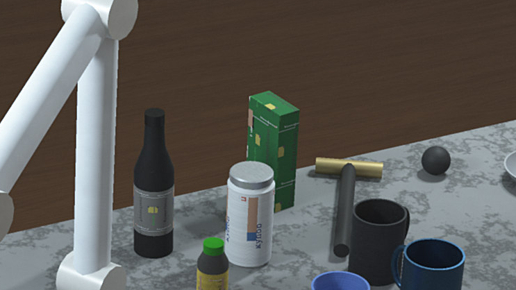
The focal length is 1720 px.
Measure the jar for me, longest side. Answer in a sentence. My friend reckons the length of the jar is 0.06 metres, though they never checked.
The span of the jar along its longest direction is 0.16 metres.
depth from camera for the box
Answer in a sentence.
Seen from the camera, the box lies at a depth of 2.66 metres.
